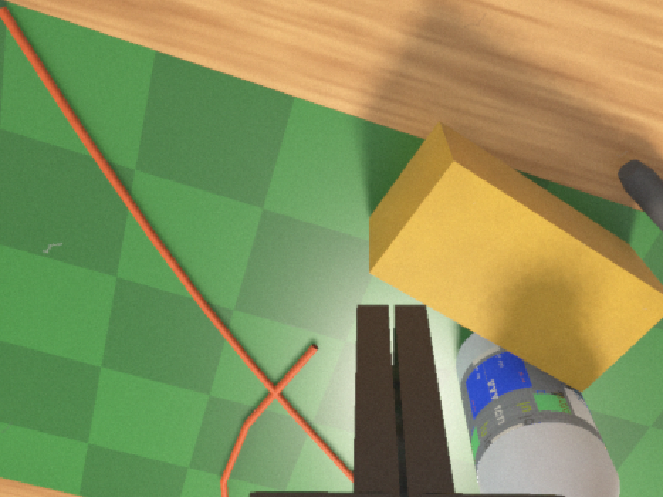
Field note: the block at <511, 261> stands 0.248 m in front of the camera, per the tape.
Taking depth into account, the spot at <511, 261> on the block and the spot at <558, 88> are 0.083 m apart.
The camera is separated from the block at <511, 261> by 0.248 m.
